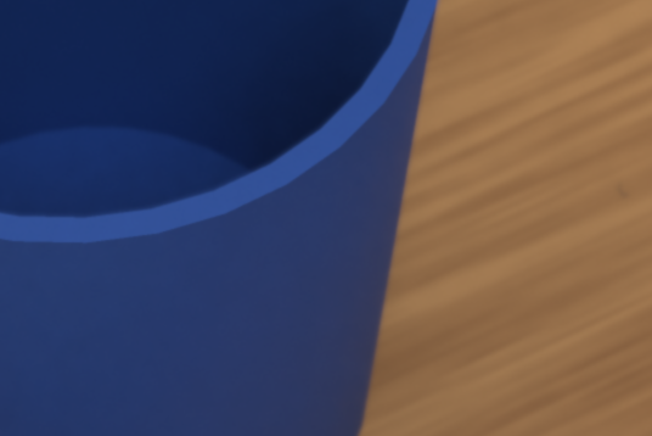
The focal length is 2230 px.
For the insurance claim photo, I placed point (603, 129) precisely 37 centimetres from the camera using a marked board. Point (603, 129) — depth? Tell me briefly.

That's 37 centimetres.

